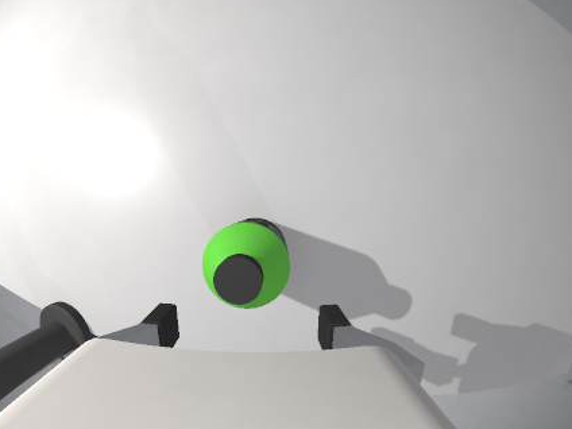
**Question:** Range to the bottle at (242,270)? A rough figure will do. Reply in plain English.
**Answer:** It's about 17 cm away.

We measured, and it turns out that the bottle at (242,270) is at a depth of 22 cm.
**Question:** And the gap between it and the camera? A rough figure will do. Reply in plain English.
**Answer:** Using the given value, 22 cm.

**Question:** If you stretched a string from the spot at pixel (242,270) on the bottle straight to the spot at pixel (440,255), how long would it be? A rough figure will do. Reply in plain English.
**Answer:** 34 cm

